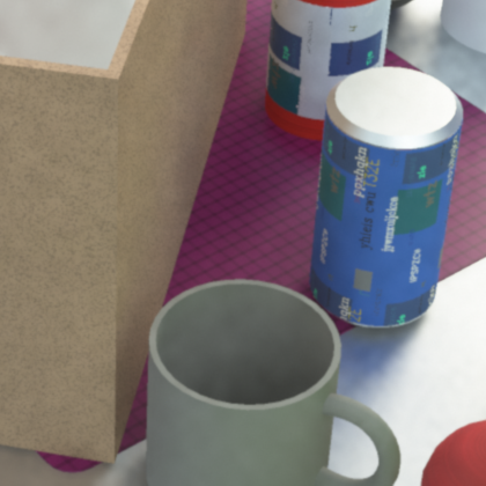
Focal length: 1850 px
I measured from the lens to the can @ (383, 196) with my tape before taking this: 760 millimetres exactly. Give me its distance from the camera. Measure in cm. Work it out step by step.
Depth = 76.0 cm (from the question)
Answer: 76.0 cm
